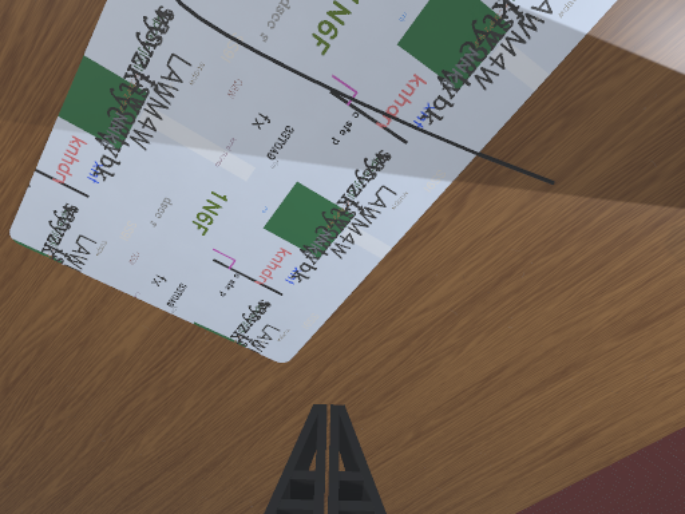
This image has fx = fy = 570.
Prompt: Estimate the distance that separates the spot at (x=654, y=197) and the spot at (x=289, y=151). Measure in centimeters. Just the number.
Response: 27.6

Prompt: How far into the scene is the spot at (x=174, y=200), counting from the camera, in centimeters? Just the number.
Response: 42

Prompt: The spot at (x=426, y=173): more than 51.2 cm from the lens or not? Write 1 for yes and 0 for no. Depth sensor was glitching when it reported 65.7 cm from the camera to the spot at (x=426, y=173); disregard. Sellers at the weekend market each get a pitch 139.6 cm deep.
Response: 0

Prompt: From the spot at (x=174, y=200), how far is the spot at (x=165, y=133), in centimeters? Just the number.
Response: 5.3

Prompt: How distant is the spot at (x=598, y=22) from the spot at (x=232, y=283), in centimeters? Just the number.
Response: 32.3

